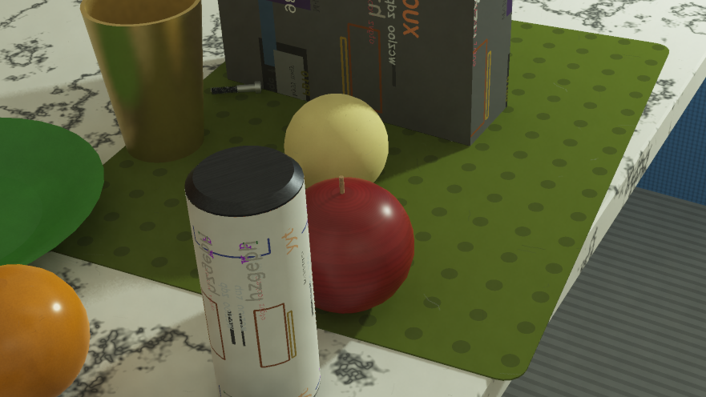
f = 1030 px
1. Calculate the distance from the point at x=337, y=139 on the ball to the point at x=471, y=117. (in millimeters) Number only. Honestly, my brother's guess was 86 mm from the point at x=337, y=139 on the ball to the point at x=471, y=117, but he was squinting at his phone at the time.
119
